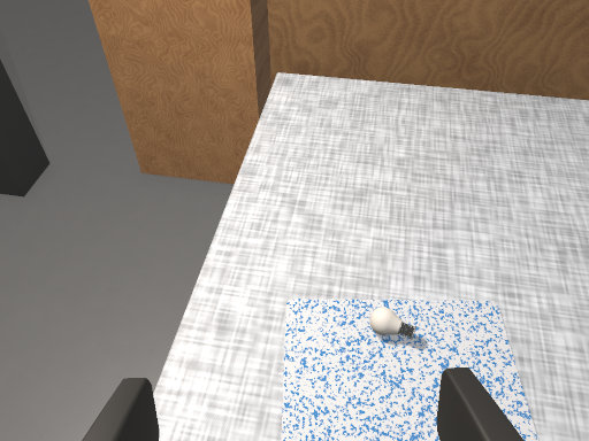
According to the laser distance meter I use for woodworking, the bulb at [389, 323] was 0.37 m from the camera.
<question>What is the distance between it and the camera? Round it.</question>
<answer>0.37 m</answer>
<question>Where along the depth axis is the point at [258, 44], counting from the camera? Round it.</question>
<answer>about 1.25 m</answer>
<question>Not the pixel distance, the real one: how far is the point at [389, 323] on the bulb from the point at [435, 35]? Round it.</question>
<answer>about 0.36 m</answer>
